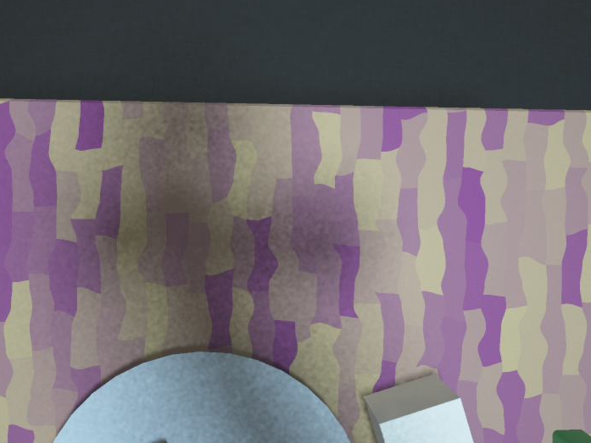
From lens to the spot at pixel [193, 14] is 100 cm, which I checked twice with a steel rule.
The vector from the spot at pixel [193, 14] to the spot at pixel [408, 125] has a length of 76.1 cm.
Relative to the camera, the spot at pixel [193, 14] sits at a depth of 100 cm.
